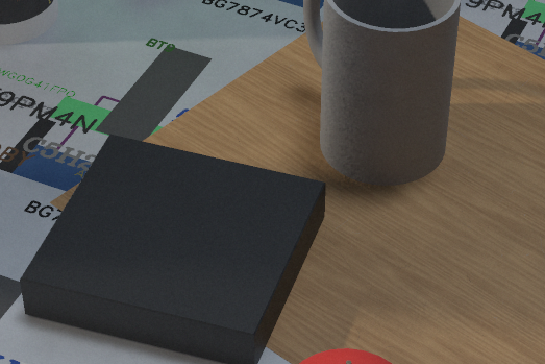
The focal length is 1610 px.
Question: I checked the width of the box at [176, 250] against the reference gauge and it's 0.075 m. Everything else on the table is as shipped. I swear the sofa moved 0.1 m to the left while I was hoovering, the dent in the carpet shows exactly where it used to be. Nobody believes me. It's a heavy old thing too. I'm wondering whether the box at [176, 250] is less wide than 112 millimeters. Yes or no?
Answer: yes

